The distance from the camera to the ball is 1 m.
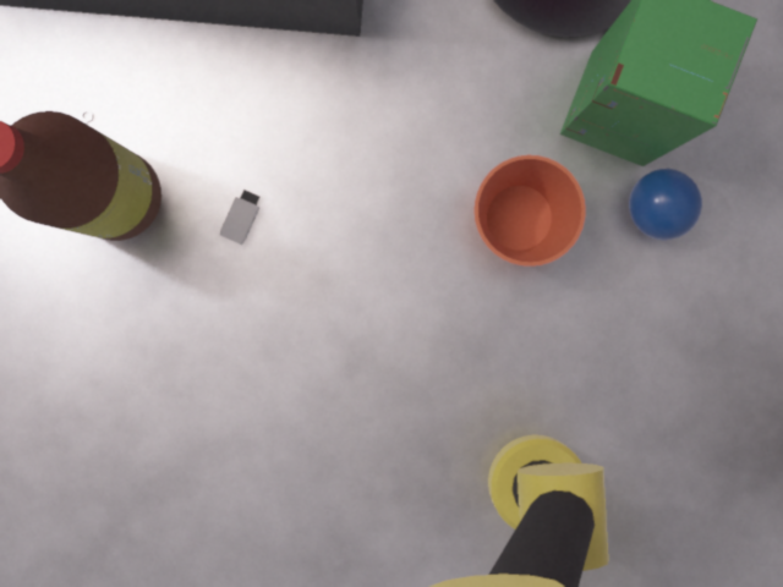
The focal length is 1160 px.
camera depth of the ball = 1 m.
